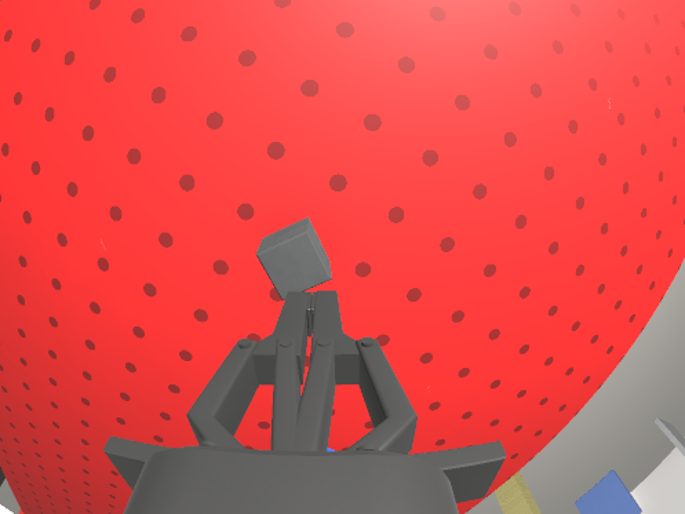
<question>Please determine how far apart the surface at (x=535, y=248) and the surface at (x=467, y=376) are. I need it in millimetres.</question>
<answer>approximately 149 mm</answer>
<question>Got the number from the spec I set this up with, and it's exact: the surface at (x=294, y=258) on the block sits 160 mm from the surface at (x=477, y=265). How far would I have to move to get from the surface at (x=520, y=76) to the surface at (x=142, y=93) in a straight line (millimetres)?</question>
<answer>approximately 298 mm</answer>
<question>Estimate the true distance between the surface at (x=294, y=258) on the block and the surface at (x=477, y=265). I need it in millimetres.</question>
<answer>160 mm</answer>
